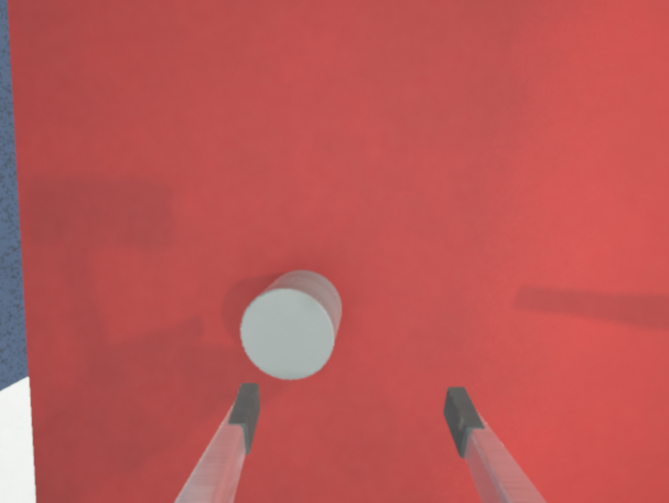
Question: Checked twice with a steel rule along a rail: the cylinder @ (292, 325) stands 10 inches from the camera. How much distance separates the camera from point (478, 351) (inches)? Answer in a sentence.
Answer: The depth is 12.1 inches.

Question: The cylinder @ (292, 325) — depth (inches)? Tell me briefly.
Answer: 10 inches.

